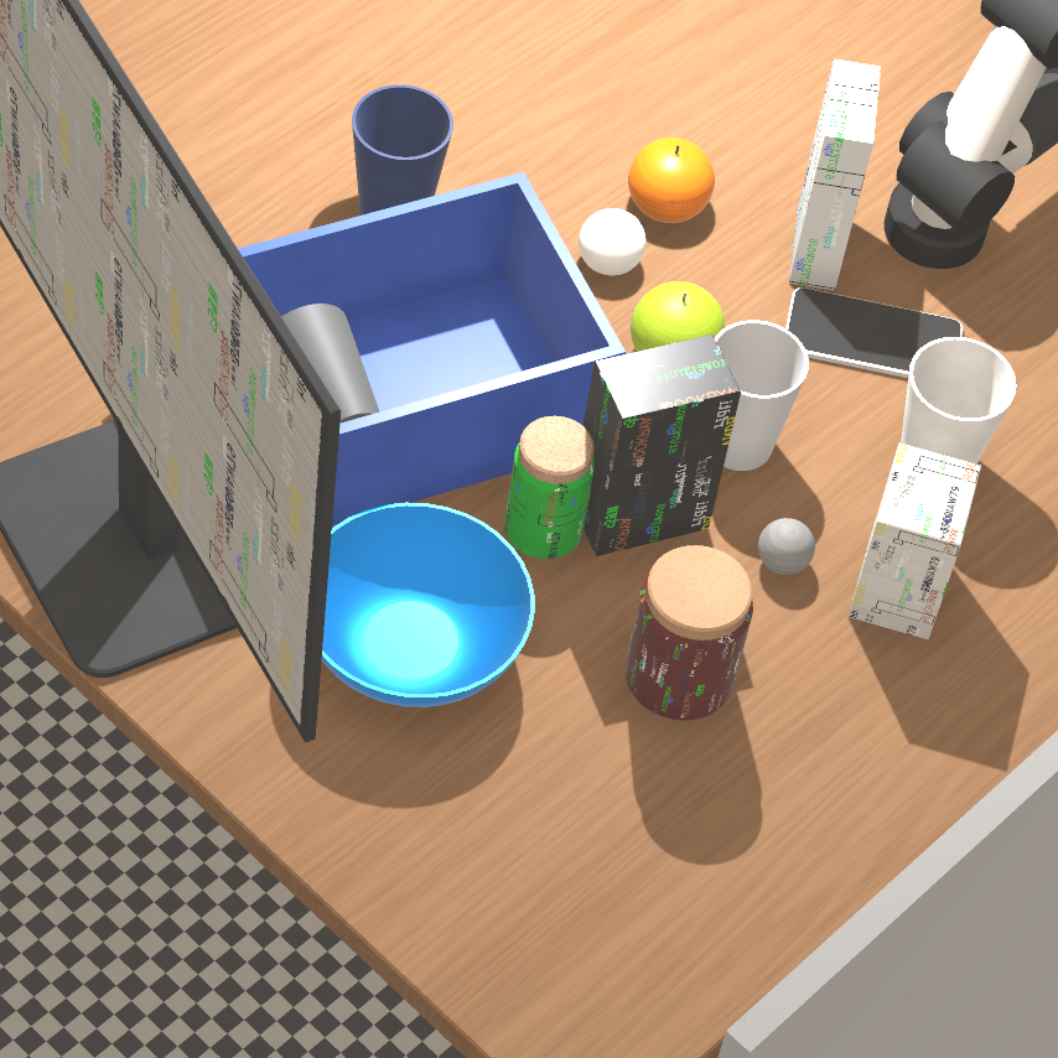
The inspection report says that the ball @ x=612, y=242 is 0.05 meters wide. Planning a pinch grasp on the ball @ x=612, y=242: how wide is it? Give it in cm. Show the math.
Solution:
Physical span ≈ 5.0 cm (from the question)
No estimate is needed, so the answer is 5.0 cm.
